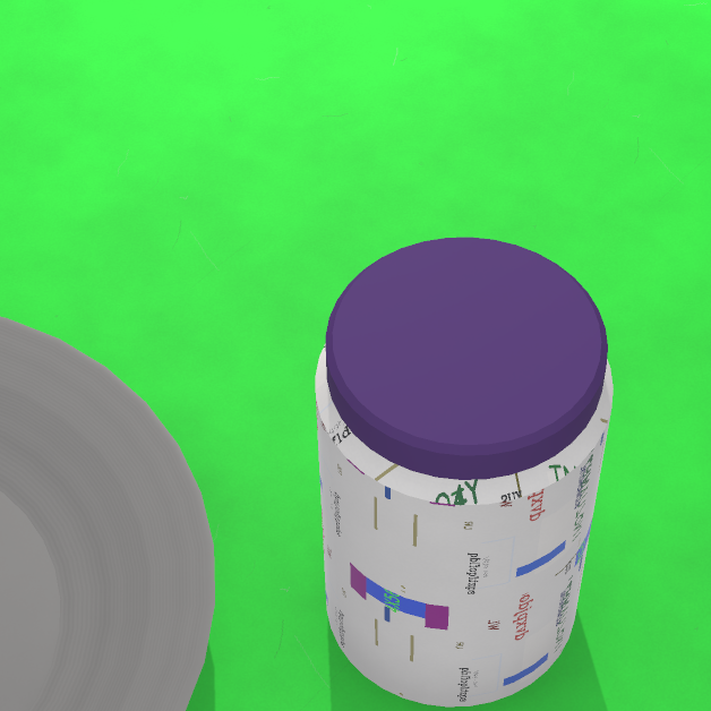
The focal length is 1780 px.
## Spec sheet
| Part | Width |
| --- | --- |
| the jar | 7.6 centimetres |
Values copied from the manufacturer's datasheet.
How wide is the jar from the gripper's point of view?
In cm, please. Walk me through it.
Real size ≈ 7.6 cm (given)
There's nothing to calculate: the width is 7.6 cm.
